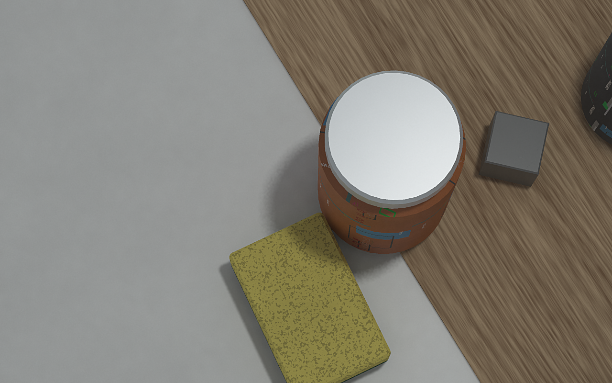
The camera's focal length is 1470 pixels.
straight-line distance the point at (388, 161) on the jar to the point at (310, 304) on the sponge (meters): 0.136
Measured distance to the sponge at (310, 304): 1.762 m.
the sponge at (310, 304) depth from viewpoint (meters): 1.762
